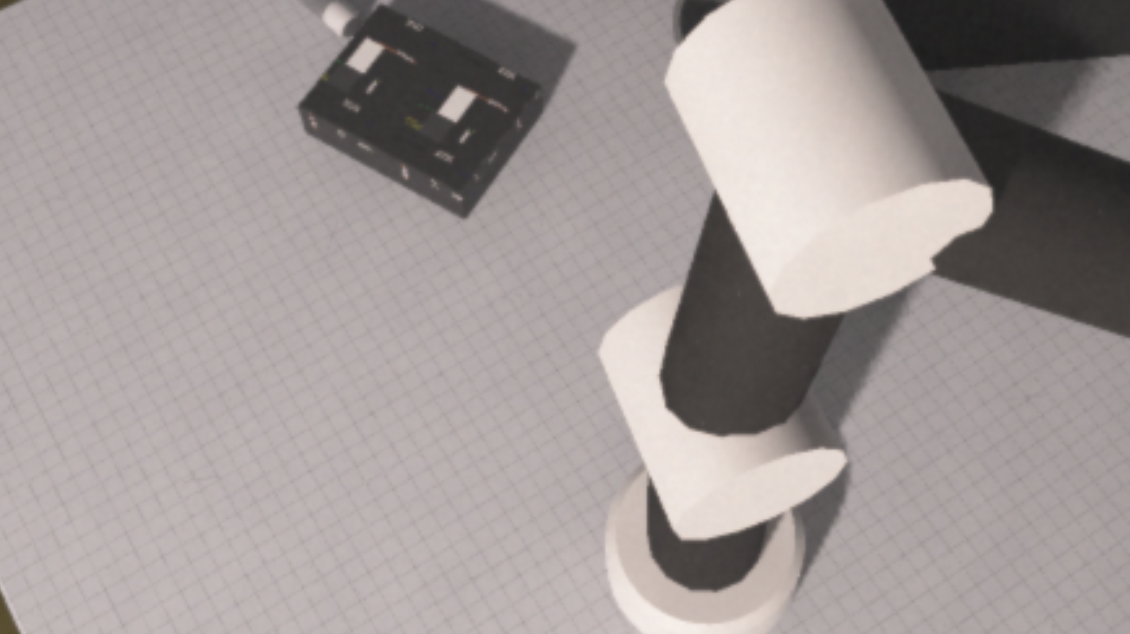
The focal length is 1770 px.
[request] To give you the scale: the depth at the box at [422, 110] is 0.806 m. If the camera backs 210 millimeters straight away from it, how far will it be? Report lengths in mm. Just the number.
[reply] 1016
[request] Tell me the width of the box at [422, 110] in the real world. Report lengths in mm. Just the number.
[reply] 94
